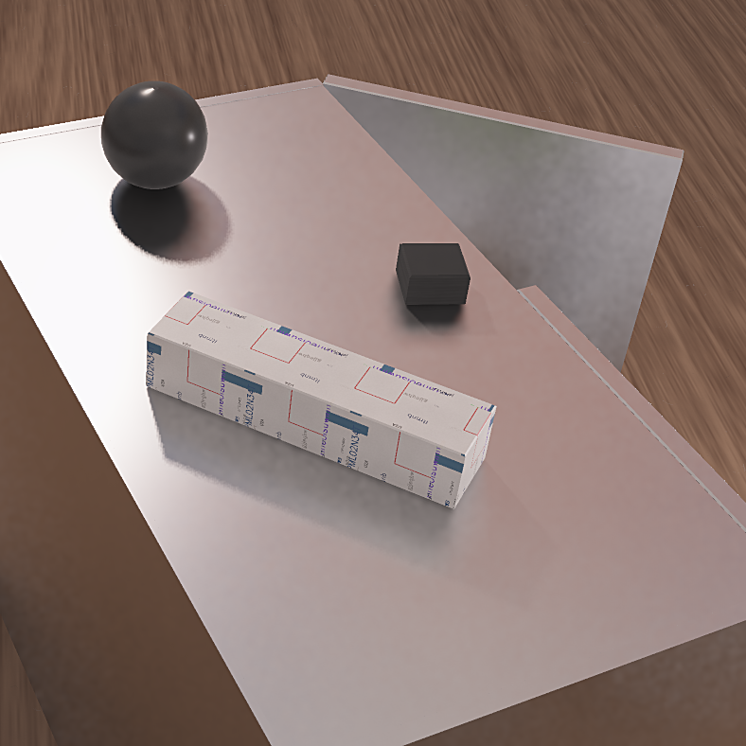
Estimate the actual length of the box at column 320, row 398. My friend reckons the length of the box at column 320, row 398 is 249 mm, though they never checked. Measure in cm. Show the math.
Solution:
Distance ≈ 77.4 cm
Endpoints: (152, 328), (482, 460)
Size in pixels = √((482 − 152)² + (460 − 328)²) = 355 px
Focal length ≈ 1510 px
Actual size = distance × size in pixels / focal length = 77.4 × 355 / 1510 = 18.2 cm
